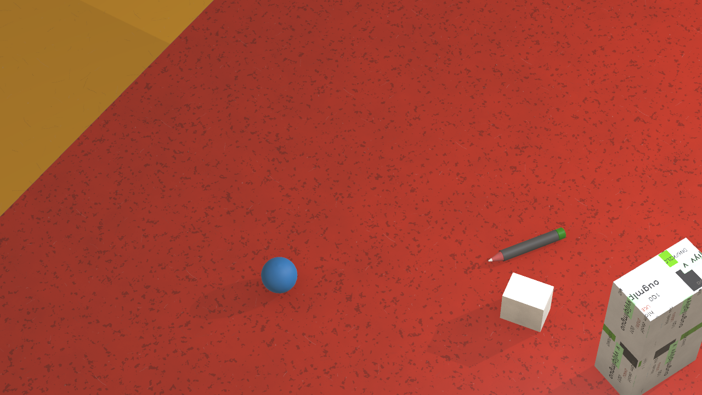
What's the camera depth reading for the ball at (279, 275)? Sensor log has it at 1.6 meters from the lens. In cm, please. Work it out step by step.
Depth = 160.0 cm (as stated)
So the depth is 160.0 cm.
